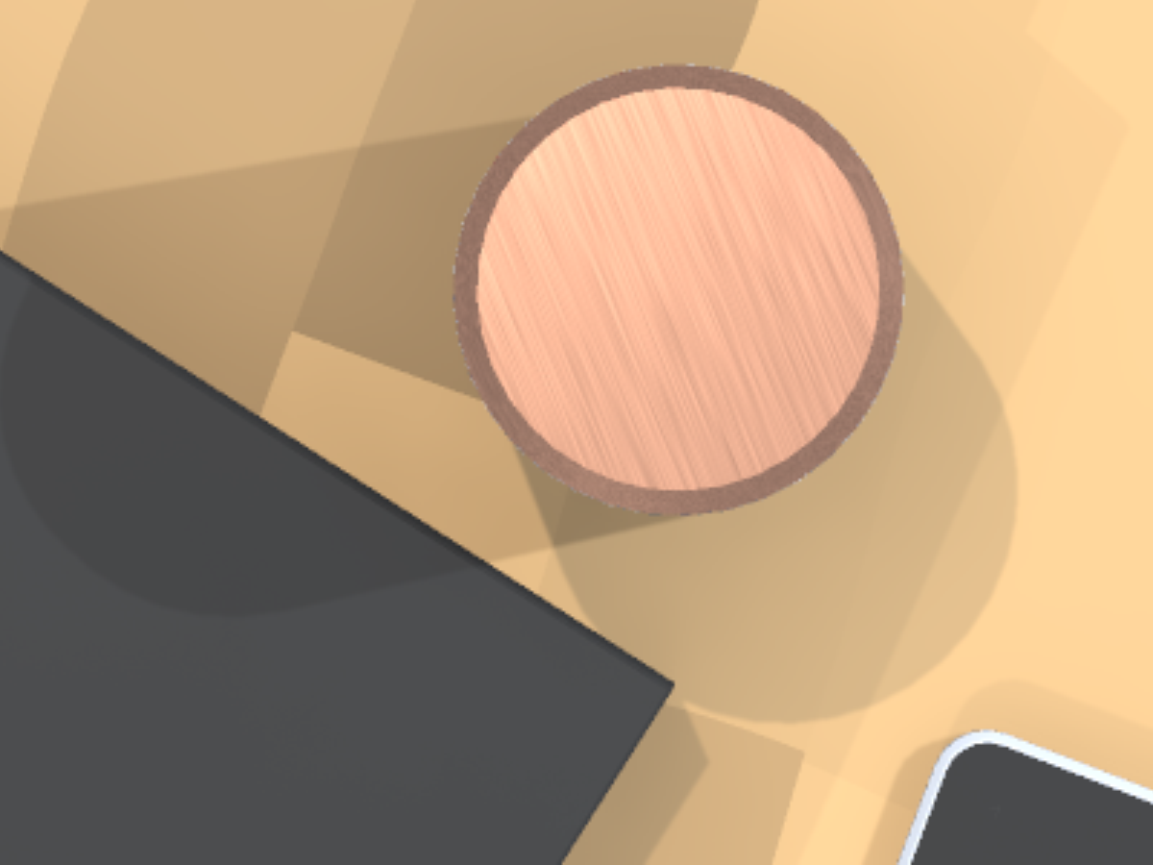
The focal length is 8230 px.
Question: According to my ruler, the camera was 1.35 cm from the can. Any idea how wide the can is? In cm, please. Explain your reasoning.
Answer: 1.35 cm can't be right, so I'll go by the picture.
Distance ≈ 135.0 cm
Endpoints: (520, 448), (838, 130)
Size in the image = √((838 - 520)² + (448 - 130)²) = 450 px
Real size = distance · size in the image / focal length = 135.0 · 450 / 8230 = 7.4 cm
